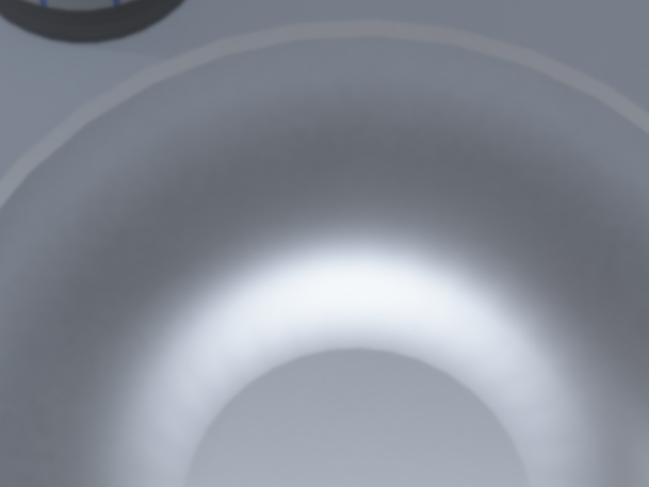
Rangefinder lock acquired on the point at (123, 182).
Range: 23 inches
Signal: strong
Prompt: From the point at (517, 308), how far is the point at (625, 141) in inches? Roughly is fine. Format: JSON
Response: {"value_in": 2}

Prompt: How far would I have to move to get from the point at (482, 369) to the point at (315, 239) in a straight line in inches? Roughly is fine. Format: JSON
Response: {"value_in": 2}

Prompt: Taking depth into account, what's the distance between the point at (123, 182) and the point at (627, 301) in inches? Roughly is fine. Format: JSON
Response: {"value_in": 5}

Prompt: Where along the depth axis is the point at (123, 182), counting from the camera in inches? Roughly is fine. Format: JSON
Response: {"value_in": 23}

